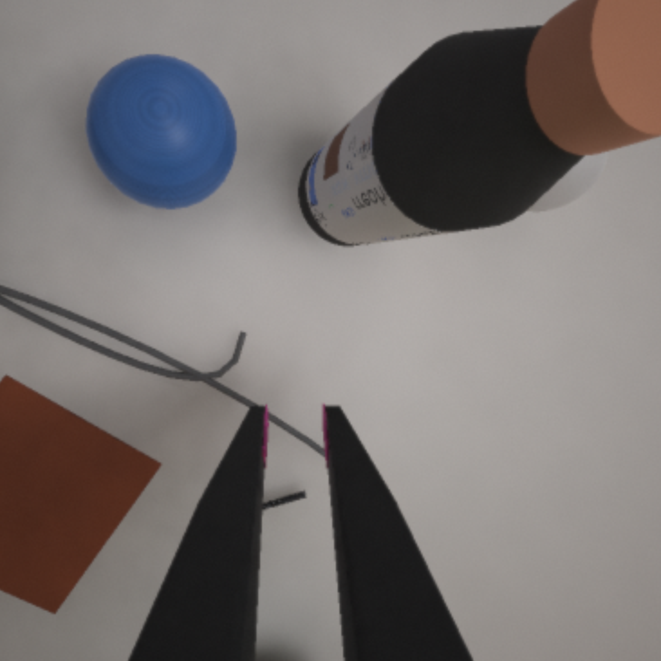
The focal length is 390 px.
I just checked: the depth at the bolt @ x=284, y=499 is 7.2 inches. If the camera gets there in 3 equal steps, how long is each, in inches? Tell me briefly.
It works out to 2.4 inches.
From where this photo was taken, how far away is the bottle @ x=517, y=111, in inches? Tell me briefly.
Depth: 2.9 inches.
